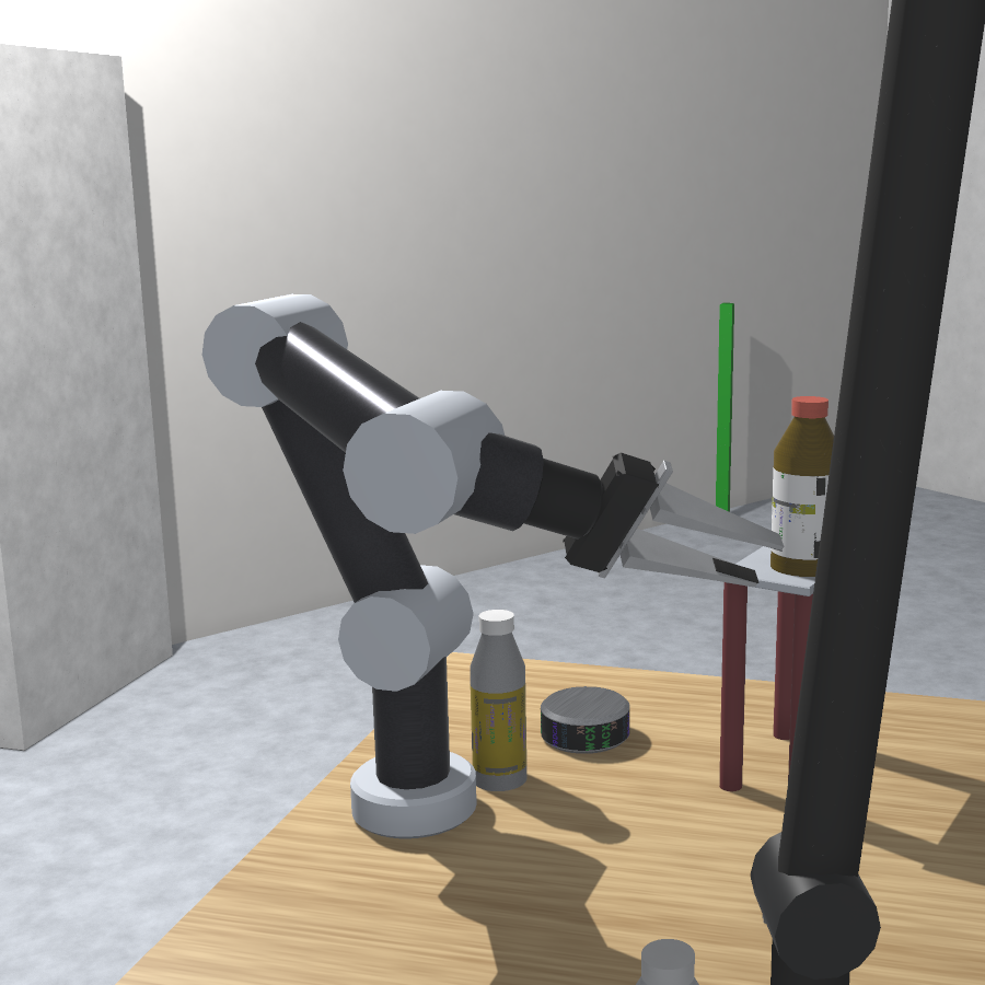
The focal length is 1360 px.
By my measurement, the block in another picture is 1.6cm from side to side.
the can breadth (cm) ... 8.3
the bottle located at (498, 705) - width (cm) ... 4.7
